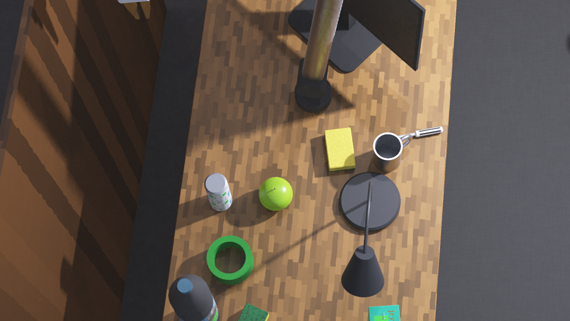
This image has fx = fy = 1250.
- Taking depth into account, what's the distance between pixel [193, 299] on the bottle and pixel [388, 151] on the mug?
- 0.66 m
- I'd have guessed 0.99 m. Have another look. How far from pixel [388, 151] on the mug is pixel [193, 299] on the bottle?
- 0.66 m
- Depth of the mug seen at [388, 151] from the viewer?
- 2.98 m
